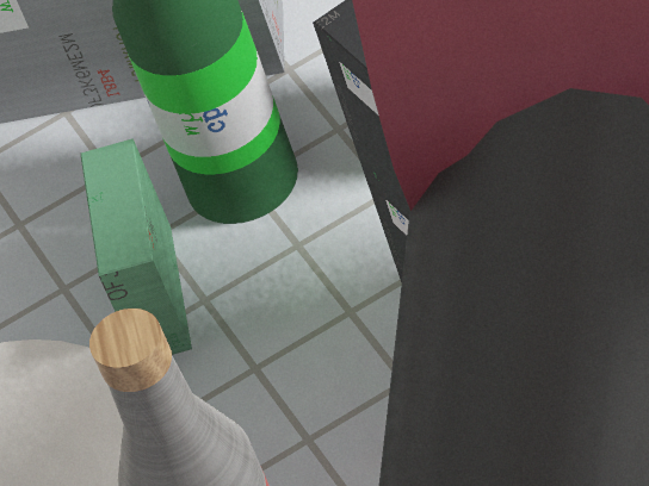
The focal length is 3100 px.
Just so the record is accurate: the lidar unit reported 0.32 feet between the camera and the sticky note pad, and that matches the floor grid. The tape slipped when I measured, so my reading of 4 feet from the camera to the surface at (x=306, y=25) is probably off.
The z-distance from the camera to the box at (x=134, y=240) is 5 feet.
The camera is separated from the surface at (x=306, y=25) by 5 feet.
